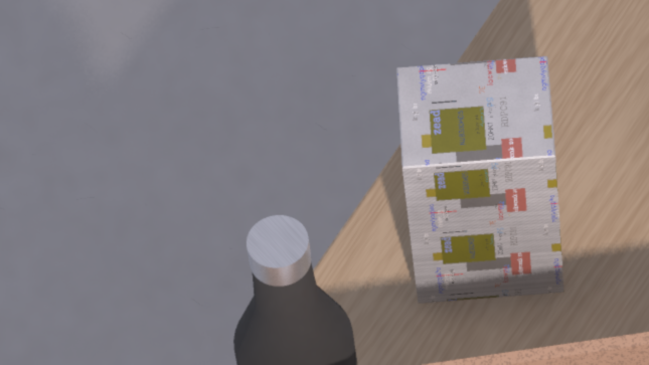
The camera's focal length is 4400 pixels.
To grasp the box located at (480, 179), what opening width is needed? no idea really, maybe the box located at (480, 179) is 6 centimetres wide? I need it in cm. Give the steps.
Depth ≈ 227.7 cm
Opposite edges: (404, 185), (556, 174)
Apparent size = sqrt((556 - 404)^2 + (185 - 174)^2) = 152 px
Physical size = depth * apparent size / focal length = 227.7 * 152 / 4400 = 7.9 cm
